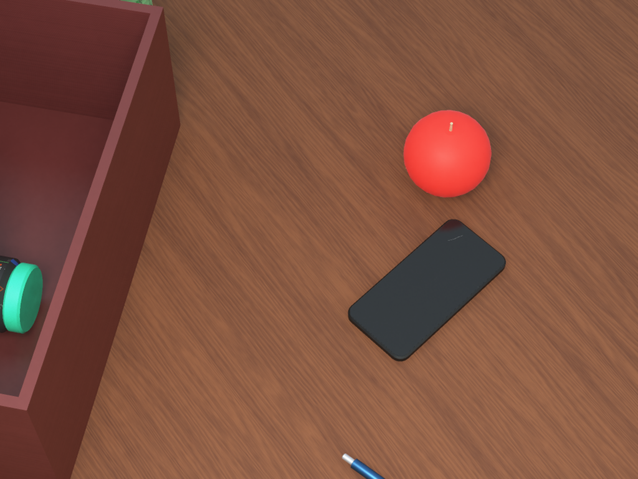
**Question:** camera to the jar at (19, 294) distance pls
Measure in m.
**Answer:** approximately 1.143 meters

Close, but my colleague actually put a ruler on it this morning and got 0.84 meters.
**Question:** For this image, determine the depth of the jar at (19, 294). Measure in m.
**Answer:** 0.84 meters

